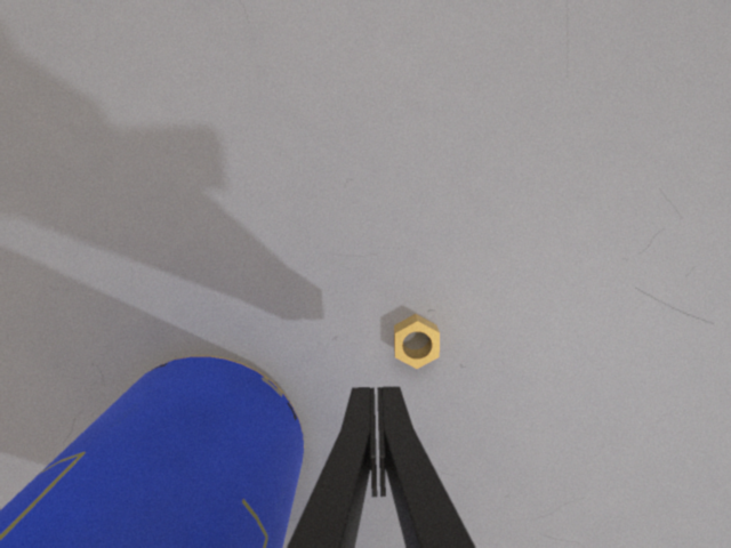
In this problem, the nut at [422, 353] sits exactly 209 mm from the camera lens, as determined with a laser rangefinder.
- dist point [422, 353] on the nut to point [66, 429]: 184 mm
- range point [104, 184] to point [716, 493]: 335 mm
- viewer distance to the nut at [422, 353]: 209 mm
